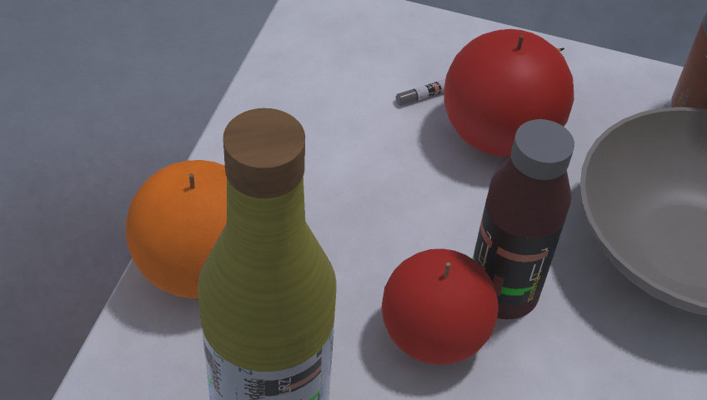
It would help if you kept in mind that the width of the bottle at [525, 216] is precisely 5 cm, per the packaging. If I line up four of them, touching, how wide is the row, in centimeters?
20 cm
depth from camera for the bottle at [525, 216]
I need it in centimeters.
63.5 cm
